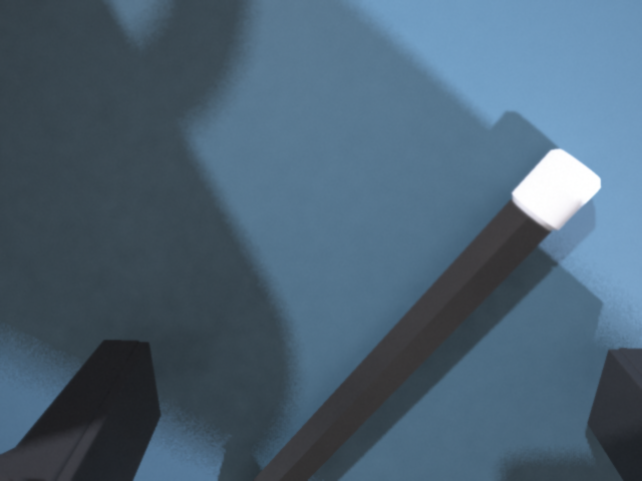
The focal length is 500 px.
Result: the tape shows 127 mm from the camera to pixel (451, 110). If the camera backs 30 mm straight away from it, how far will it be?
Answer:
157 mm
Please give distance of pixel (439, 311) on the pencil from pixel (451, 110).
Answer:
52 mm
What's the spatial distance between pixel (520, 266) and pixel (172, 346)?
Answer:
108 mm
